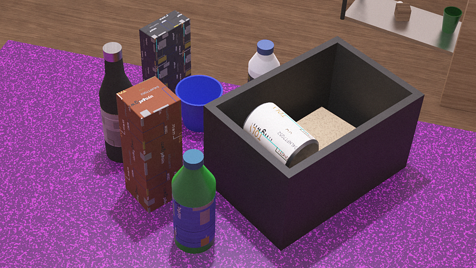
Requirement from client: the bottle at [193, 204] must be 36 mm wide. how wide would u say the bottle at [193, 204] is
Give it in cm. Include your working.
Distance ~ 115.2 cm
Edges: (172, 201), (215, 201)
Size in the image = 215 - 172 = 43 px
Focal length ~ 770 px
Physical size = distance * size in the image / focal length = 115.2 * 43 / 770 = 6.4 cm
